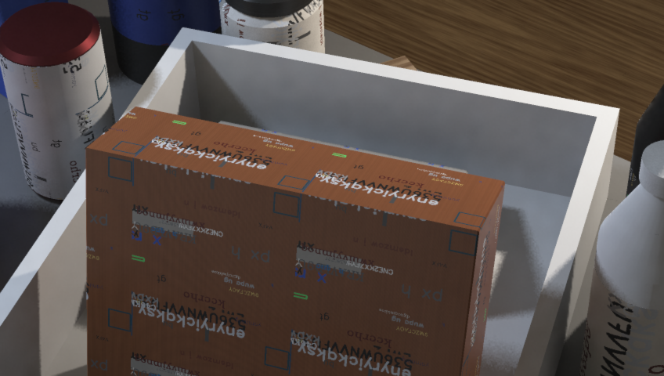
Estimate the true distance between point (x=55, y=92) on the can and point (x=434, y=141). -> 25.1cm
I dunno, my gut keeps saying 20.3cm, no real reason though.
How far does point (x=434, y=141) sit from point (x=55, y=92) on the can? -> 25.1cm
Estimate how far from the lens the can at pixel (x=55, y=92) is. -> 92.5cm
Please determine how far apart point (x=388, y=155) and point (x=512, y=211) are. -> 9cm
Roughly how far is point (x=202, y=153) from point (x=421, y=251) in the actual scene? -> 12.9cm
